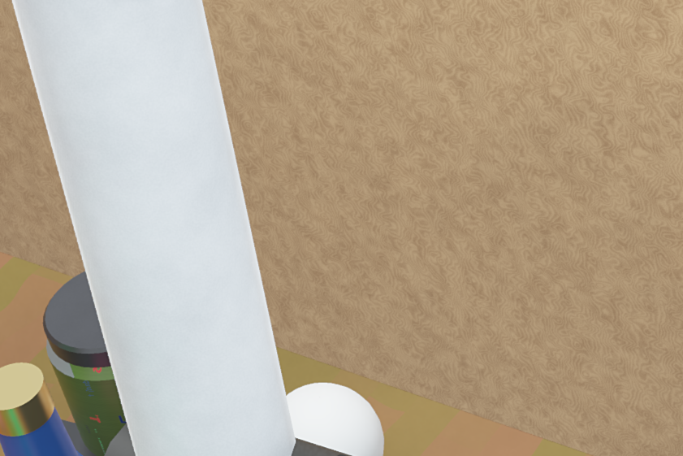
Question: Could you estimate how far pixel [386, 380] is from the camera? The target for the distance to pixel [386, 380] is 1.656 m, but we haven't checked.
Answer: about 1.866 m

